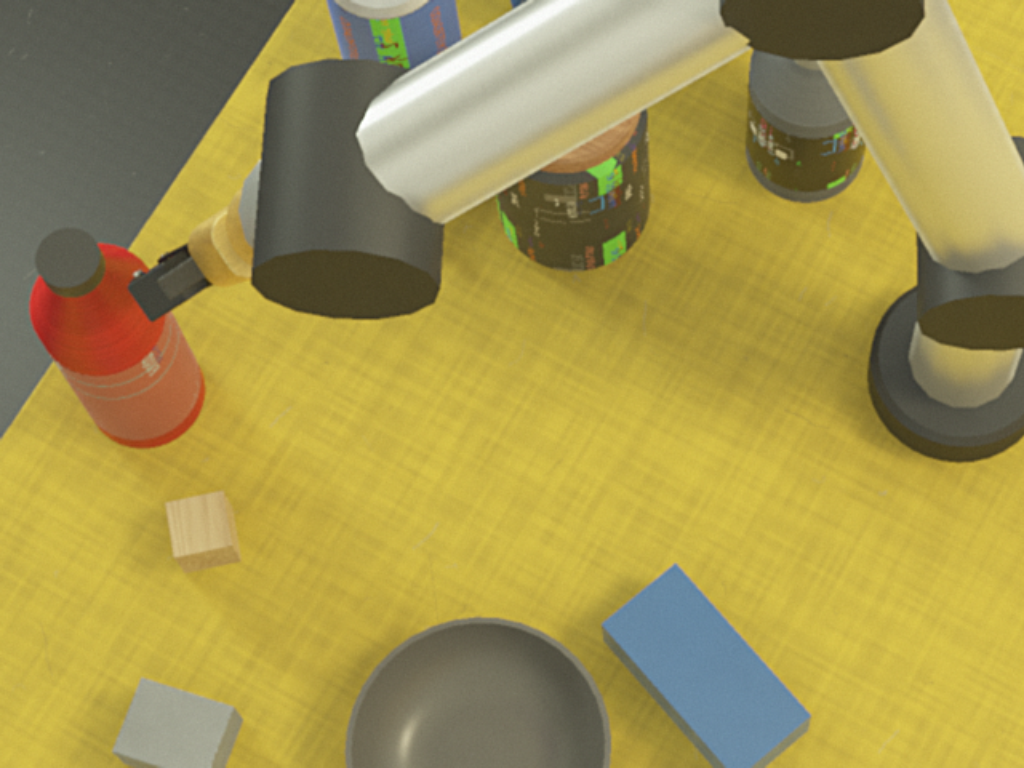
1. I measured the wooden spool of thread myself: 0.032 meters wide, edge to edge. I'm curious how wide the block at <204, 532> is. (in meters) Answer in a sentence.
I'd say 0.03 meters.
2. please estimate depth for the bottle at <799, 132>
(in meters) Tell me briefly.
1.33 meters.
